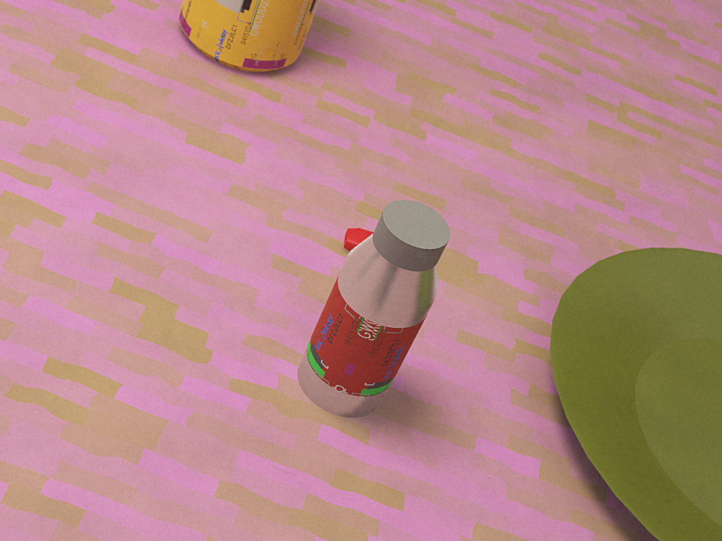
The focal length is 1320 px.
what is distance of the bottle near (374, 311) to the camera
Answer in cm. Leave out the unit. 55.4
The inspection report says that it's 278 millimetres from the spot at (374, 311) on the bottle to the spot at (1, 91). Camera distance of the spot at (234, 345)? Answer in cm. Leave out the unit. 65.6
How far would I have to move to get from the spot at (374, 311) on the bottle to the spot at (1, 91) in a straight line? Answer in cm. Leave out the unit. 27.8
